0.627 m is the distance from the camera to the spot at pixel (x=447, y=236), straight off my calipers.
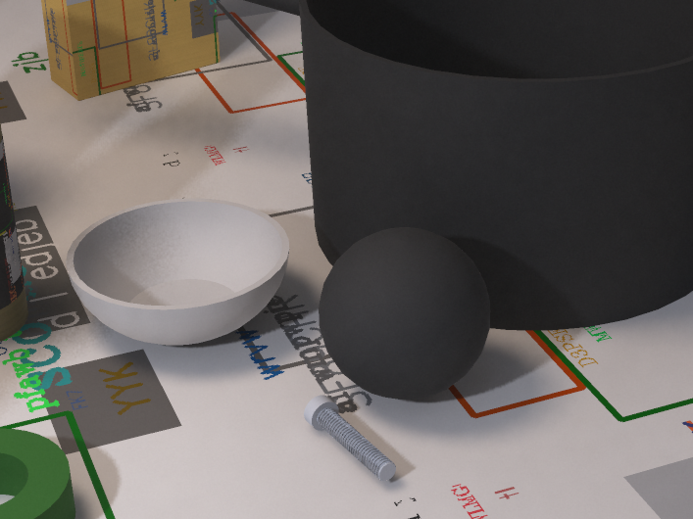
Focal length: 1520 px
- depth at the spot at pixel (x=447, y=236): 0.627 m.
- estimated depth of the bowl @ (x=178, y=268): 0.679 m.
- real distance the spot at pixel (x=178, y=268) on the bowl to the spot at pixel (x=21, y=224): 0.1 m.
